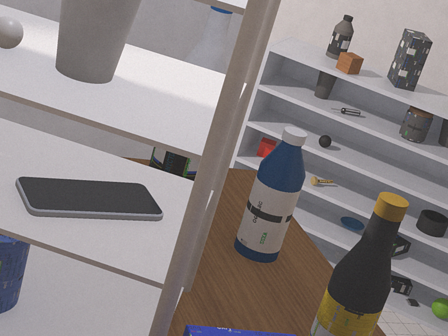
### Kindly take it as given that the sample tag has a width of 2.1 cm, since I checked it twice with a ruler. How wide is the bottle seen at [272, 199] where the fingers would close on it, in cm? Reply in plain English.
That'd be about 5.9 cm.

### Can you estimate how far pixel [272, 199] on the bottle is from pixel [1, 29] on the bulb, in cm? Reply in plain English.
Looks like 45.2 cm.

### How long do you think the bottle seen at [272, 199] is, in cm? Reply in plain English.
Roughly 18.4 cm.

